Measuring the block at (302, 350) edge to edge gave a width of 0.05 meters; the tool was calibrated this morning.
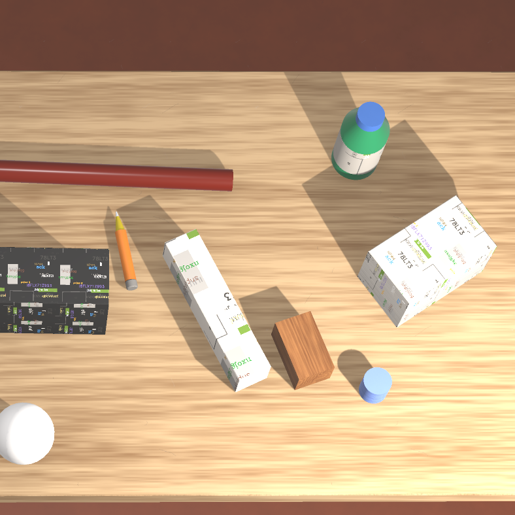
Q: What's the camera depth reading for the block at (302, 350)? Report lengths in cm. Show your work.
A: Physical span ≈ 5.0 cm (as stated)
Endpoints: (282, 359), (323, 341)
Apparent span = √((323 - 282)² + (359 - 341)²) = 45 px
Focal length ≈ 2000 px
Distance from the camera = focal length × physical span / apparent span = 2000 × 5.0 / 45 = 222.2 cm
